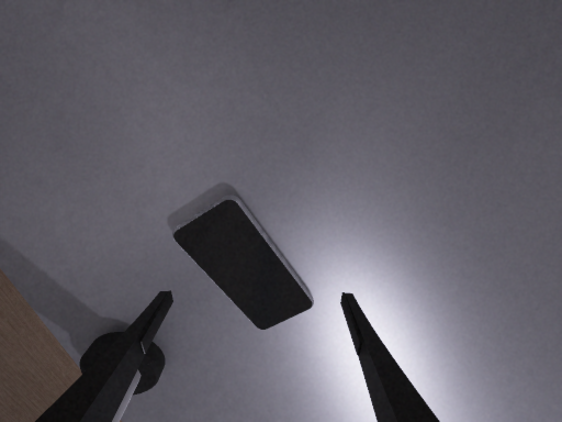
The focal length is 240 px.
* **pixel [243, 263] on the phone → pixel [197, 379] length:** 20.8 centimetres
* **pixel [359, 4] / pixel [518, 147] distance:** 17.7 centimetres
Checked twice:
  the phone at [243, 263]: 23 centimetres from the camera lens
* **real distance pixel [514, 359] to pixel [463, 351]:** 7.6 centimetres
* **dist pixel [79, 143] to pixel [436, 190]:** 30.4 centimetres
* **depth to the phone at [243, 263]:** 23 centimetres
